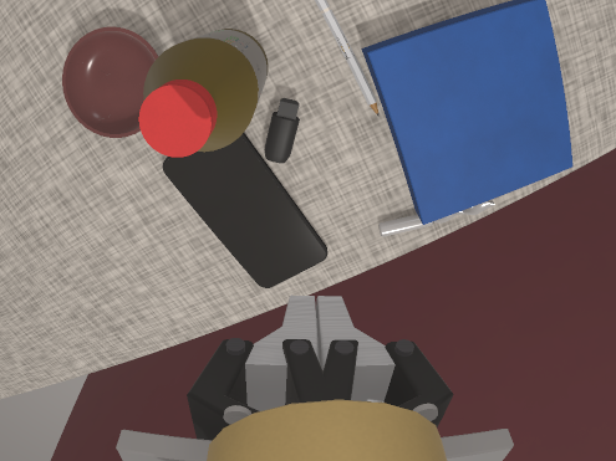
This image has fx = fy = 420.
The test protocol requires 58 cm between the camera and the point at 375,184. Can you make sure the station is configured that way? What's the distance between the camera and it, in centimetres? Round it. 33
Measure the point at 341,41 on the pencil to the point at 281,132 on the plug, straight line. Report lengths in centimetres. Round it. 8
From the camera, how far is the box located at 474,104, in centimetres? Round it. 27
